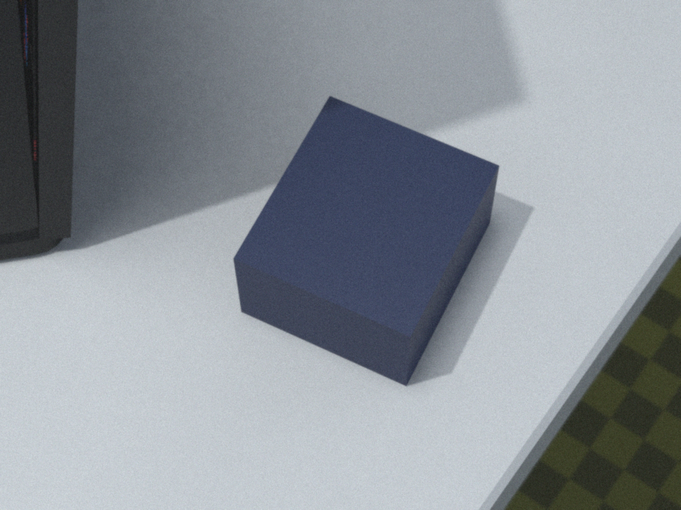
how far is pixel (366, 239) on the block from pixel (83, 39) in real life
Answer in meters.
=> approx. 0.117 metres
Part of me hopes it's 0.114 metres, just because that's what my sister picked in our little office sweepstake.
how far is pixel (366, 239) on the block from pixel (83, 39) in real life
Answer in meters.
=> approx. 0.117 metres
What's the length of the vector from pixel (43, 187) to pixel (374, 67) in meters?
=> approx. 0.106 metres
